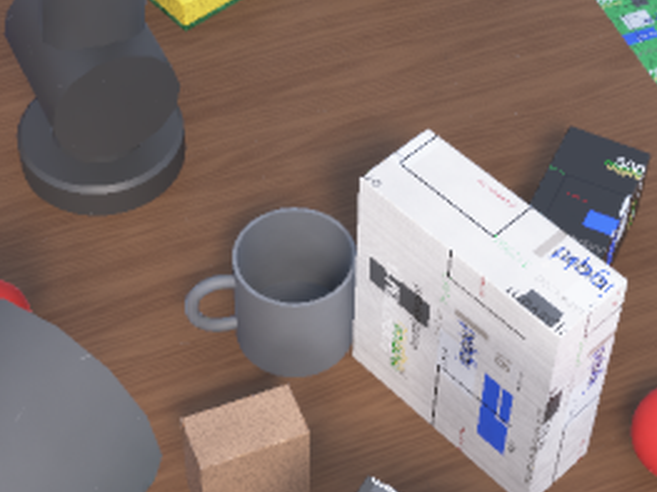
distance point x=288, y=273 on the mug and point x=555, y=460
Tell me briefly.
254 mm or so.
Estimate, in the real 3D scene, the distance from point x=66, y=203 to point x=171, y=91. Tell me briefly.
132 mm or so.
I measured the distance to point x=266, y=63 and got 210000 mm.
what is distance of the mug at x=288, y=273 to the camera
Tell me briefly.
1265 mm or so.
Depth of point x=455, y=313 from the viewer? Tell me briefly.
Somewhere near 1079 mm.
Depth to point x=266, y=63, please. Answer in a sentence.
About 1420 mm, going by the photo. Is 210000 mm a typo?
